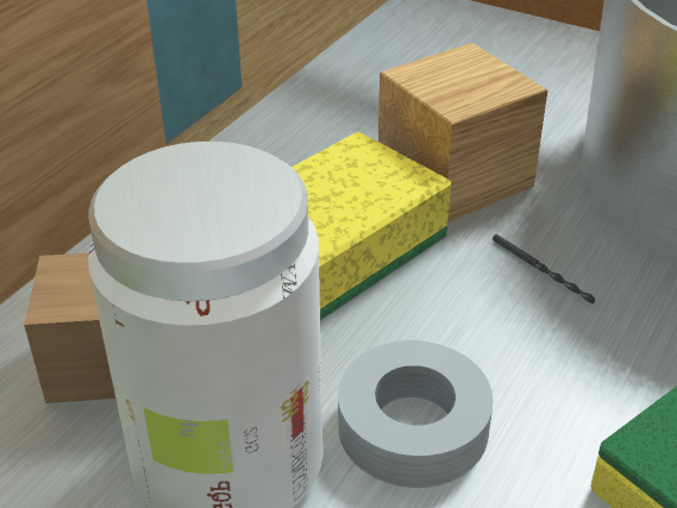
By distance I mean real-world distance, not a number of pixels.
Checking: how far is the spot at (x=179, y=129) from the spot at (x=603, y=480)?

~69.2 in

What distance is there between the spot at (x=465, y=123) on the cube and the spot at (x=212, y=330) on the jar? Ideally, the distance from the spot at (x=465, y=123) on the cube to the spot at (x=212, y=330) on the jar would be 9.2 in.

~8.8 in

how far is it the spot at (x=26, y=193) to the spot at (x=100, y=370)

~19.1 in

